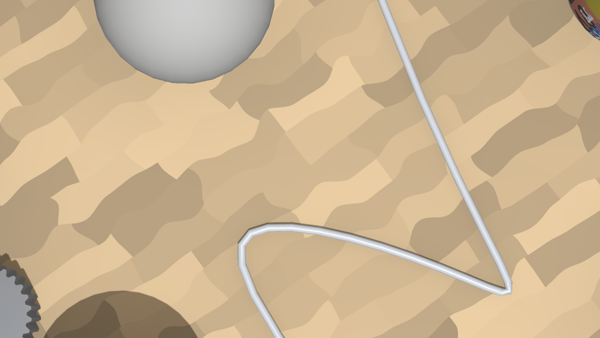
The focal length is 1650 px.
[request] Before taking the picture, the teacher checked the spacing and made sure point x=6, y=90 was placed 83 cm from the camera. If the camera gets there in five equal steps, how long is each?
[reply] That comes to 16.6 cm.
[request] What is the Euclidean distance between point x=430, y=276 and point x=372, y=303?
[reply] 3.2 cm
